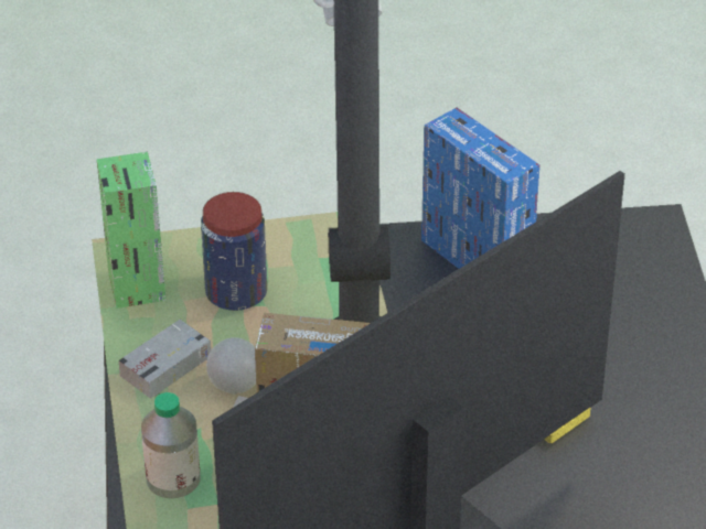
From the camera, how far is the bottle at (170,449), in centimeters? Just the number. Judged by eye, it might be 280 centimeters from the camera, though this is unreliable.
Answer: 263
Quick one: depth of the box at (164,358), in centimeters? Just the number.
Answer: 283
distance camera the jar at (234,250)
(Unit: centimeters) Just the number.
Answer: 286
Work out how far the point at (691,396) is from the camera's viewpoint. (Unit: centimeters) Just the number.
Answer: 282
